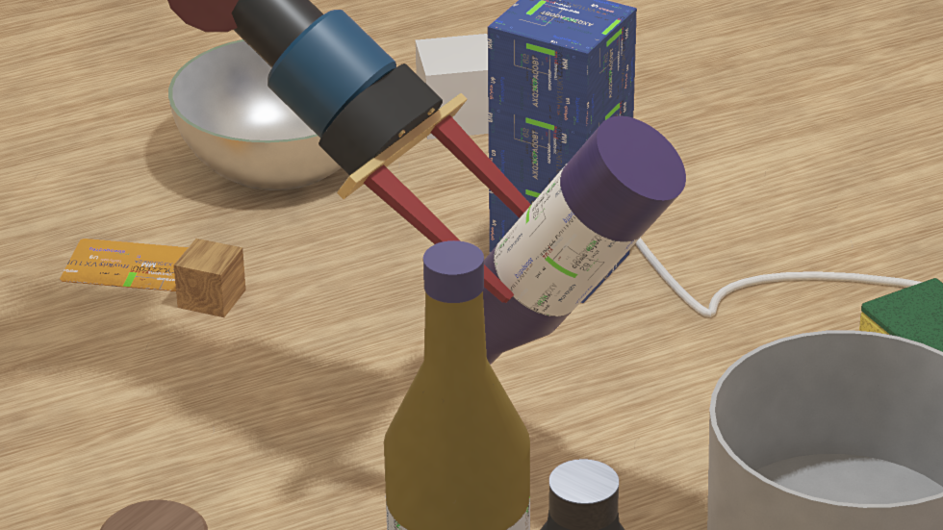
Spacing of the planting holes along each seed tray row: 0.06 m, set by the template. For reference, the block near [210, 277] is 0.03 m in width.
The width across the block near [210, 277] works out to 0.03 m.
